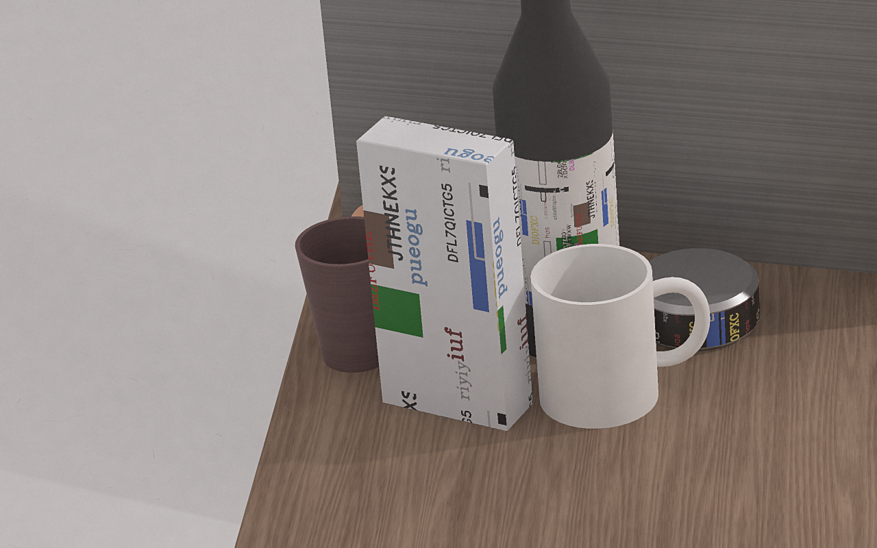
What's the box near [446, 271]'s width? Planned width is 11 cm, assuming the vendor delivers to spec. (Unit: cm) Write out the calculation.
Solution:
Distance ~ 208.7 cm
Endpoints: (370, 278), (522, 267)
Size in pixels = sqrt((522 - 370)**2 + (278 - 267)**2) = 152 px
Focal length ~ 3280 px
Actual size = distance * size in pixels / focal length = 208.7 * 152 / 3280 = 9.7 cm
